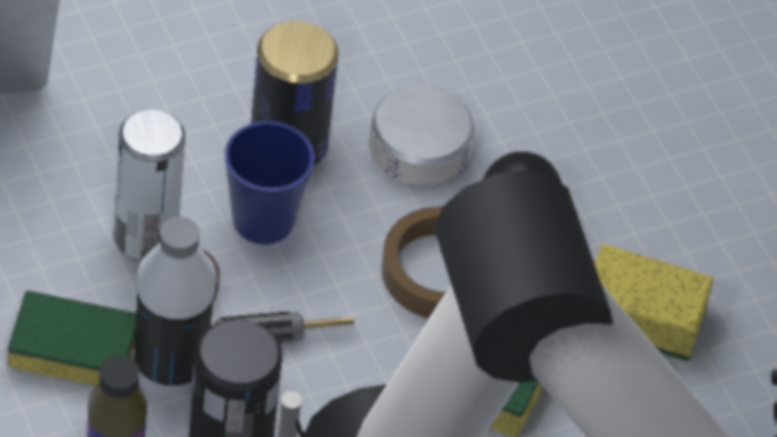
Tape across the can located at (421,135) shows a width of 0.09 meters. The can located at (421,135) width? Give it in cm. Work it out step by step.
True span: about 9.0 cm (from the question)
So the width is 9.0 cm.
